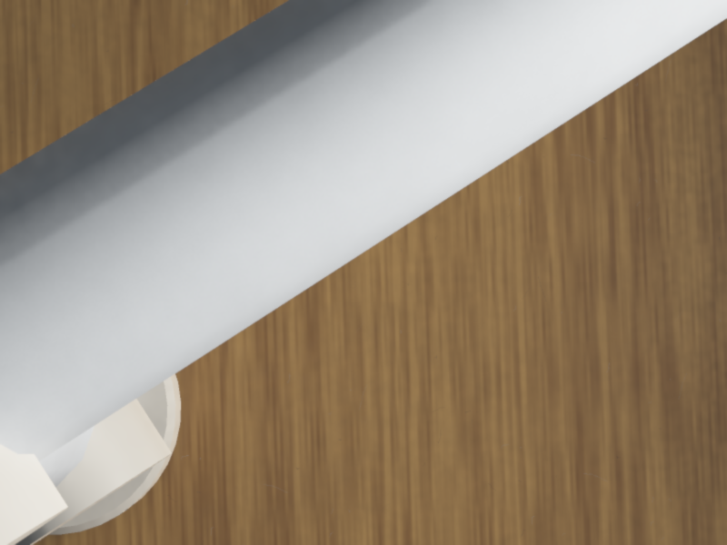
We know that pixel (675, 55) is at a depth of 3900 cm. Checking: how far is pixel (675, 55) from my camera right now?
Roughly 97.4 cm. The 3900 cm figure must have the wrong number or unit.
